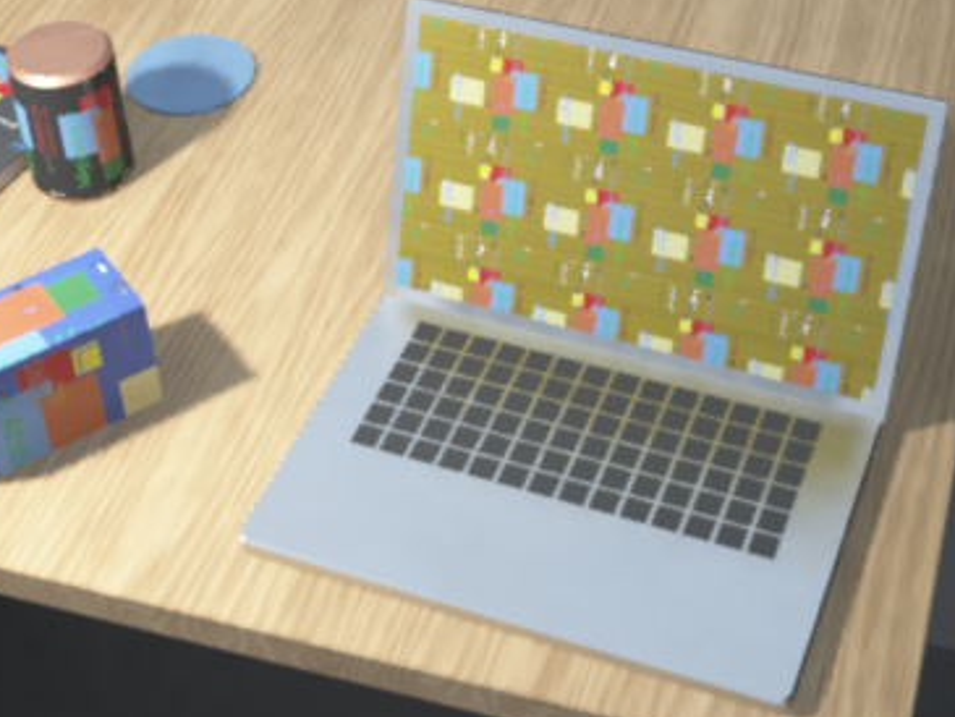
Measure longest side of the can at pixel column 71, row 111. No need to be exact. It comes to about 13 cm.
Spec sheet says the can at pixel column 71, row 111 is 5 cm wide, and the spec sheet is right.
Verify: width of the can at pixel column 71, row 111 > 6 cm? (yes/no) no
